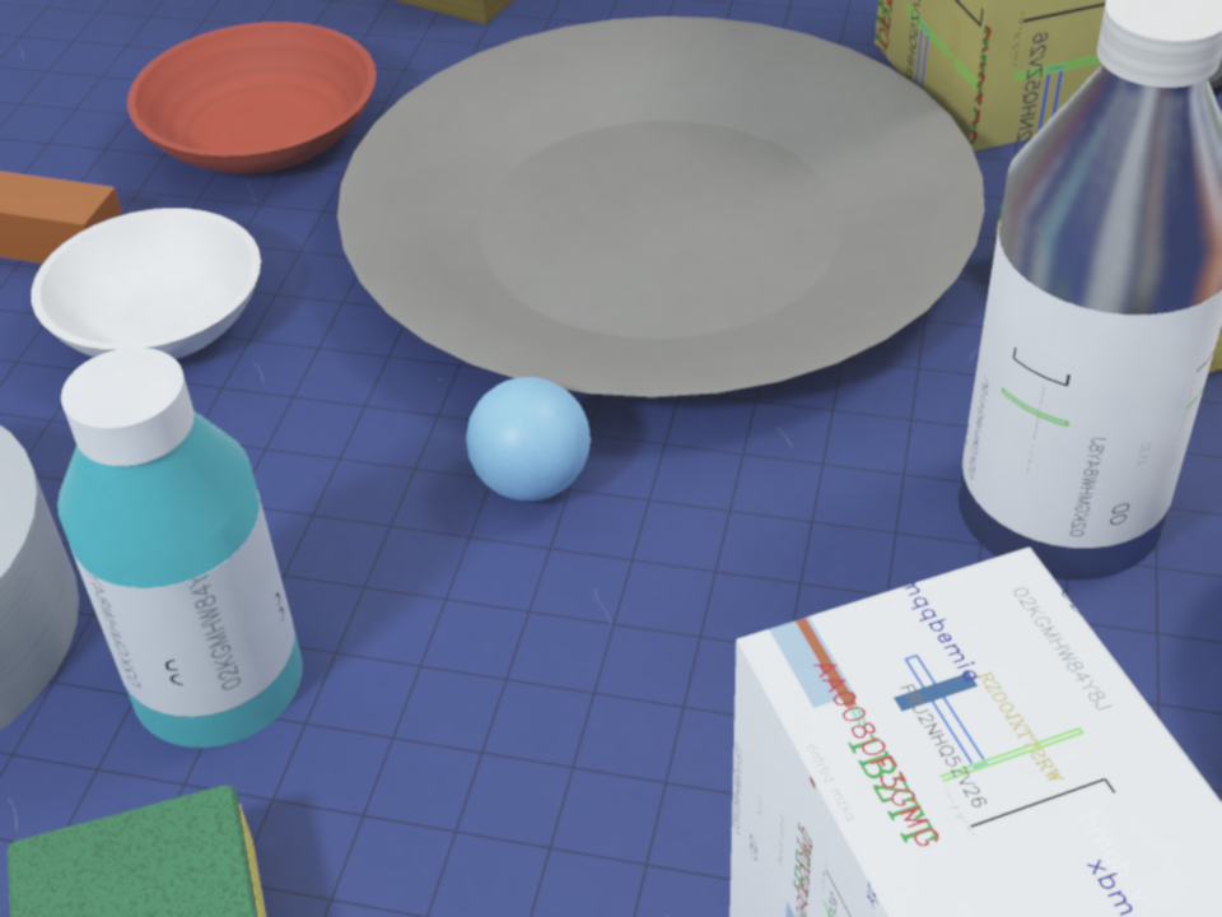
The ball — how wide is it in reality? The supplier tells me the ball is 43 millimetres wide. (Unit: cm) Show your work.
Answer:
True size = 4.3 cm (your figure)
Answer: 4.3 cm
